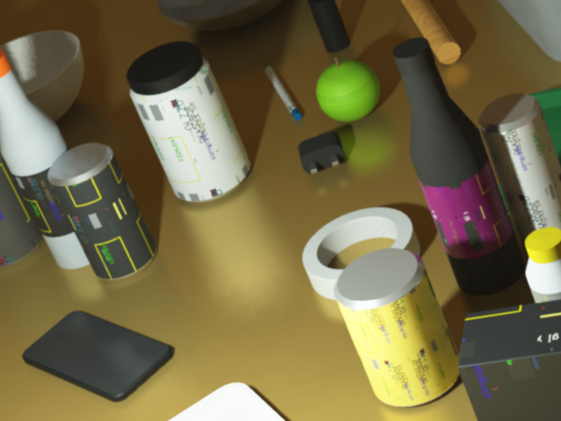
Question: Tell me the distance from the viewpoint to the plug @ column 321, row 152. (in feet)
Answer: 6 ft

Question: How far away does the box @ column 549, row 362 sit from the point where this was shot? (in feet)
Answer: 4.6 ft

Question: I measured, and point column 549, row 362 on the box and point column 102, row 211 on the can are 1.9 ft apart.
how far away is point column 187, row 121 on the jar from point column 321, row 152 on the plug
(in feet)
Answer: 0.5 ft

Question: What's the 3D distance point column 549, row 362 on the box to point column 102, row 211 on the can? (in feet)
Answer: 1.9 ft

